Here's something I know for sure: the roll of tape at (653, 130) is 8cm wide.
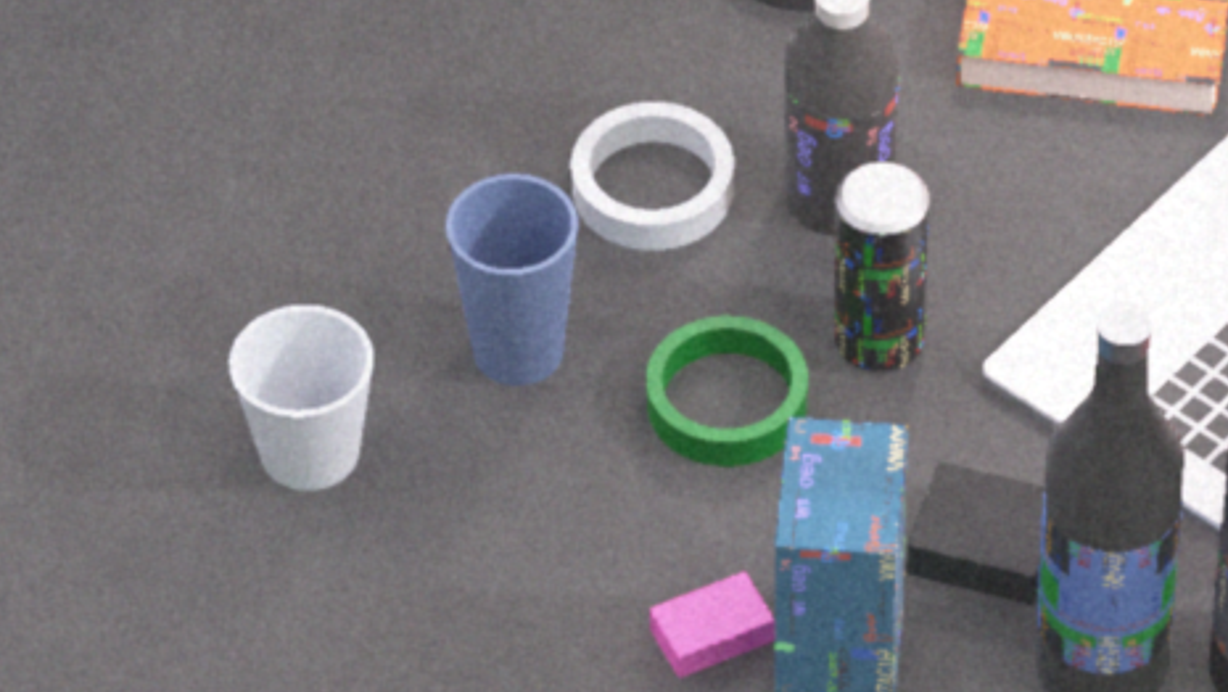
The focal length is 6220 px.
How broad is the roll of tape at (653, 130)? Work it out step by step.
True size ~ 8.0 cm (as stated)
No estimate is needed, so the answer is 8.0 cm.
